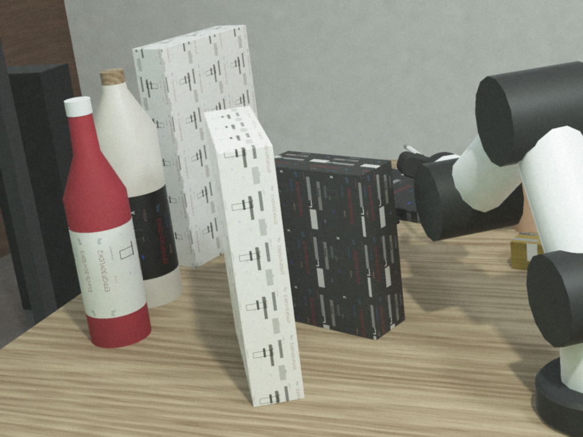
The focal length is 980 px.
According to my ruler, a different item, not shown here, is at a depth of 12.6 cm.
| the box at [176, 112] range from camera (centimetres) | 135.9 |
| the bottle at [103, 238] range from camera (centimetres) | 115.3 |
